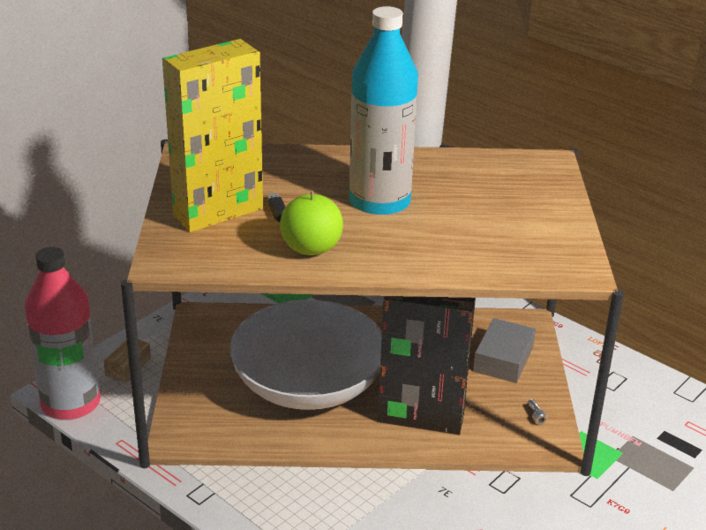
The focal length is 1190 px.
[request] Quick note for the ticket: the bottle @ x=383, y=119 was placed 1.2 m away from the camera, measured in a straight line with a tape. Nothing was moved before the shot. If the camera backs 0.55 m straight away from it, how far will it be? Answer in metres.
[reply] That would be 1.75 m.
